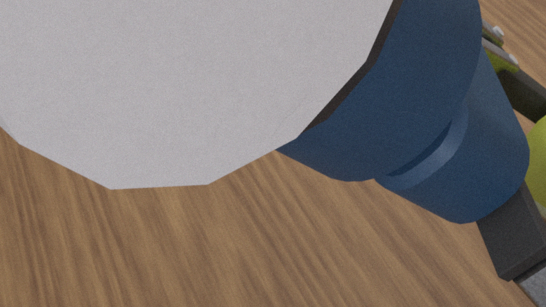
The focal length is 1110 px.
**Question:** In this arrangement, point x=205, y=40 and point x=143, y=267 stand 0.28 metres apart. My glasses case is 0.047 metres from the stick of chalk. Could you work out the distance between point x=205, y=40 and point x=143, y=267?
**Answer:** 0.28 metres

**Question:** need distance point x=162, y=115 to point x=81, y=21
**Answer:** Approximately 0.023 metres

